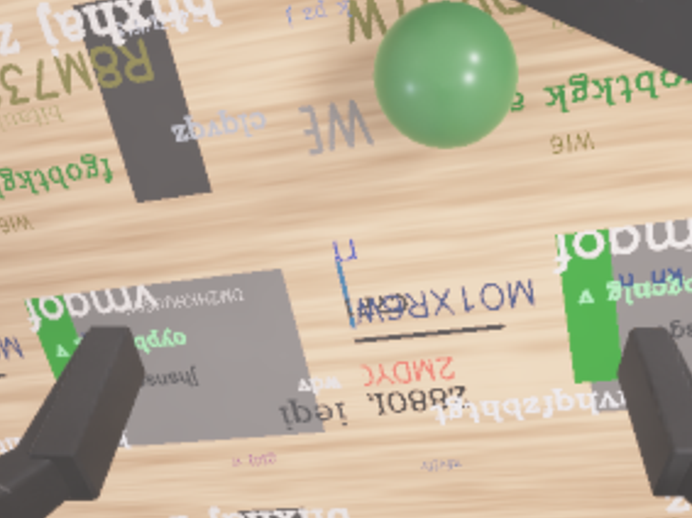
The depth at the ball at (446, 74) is 7 inches.
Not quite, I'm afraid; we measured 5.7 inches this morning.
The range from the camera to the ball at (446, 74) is 5.7 inches.
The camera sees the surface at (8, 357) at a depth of 9.9 inches.
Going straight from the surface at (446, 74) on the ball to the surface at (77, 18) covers 4.4 inches.
